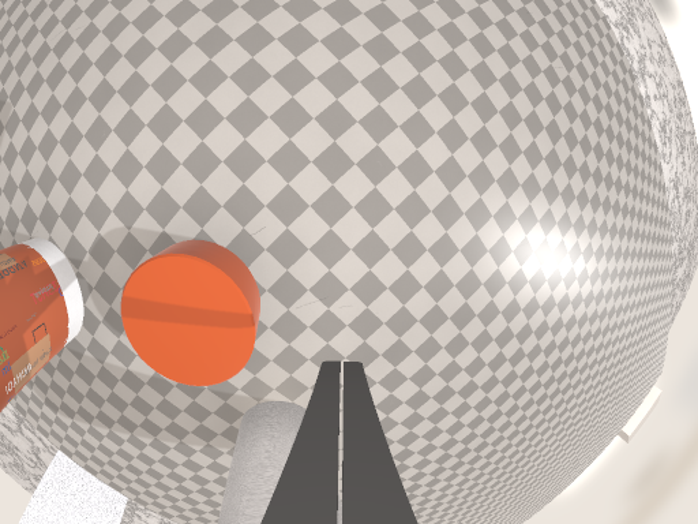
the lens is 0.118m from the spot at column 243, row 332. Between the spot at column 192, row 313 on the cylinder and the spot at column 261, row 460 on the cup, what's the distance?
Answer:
about 0.078m
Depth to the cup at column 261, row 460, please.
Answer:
about 0.116m
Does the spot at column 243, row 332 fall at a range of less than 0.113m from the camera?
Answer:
no
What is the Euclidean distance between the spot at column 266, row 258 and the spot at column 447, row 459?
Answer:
about 0.241m
